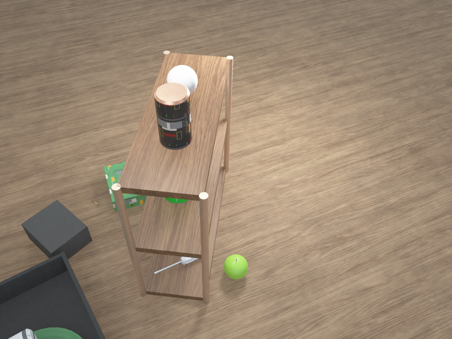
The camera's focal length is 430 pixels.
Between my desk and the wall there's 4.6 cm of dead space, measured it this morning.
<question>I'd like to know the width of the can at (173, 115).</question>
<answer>6.4 cm</answer>
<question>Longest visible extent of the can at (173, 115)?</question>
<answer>13.1 cm</answer>
